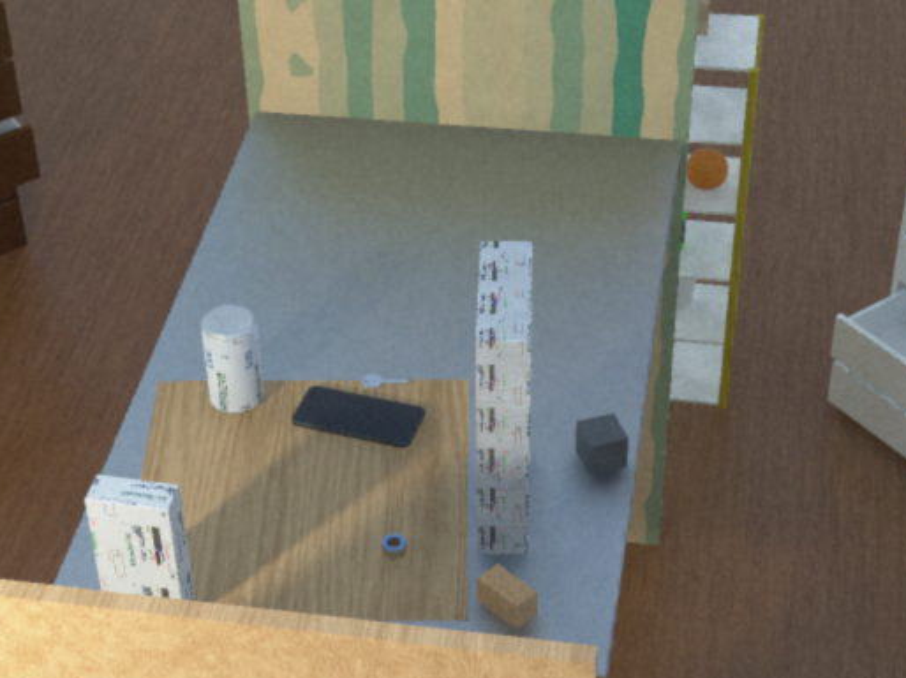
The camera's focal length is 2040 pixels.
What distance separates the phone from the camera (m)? 2.5m.
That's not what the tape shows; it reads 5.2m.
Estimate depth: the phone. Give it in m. 5.2m.
